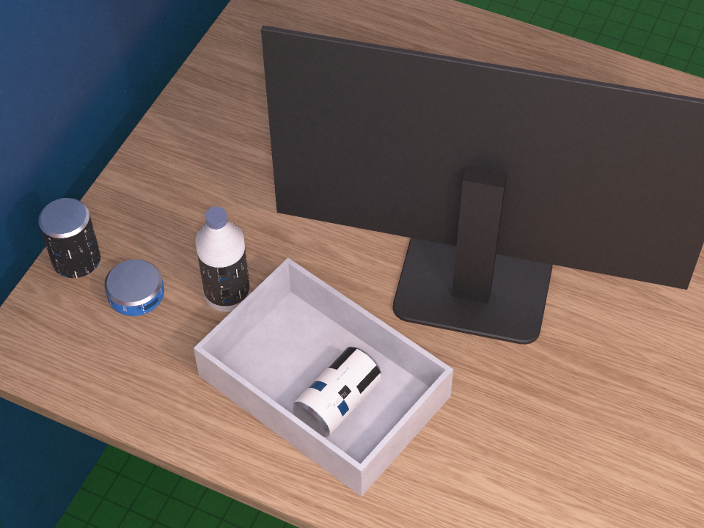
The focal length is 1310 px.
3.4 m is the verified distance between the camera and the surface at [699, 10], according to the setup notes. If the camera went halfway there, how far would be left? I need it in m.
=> 1.7 m.
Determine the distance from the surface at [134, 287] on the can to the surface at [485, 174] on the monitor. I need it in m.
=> Around 0.56 m.
